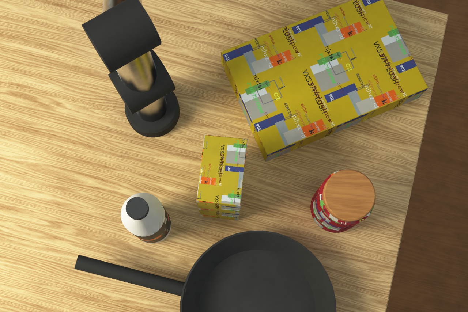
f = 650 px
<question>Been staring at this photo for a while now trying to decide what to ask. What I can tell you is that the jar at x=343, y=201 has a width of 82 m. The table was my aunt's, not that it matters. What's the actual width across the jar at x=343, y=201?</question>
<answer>About 82 mm, going by the photo. Is 82 m a typo?</answer>
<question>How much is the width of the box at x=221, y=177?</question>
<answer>Approximately 61 mm.</answer>
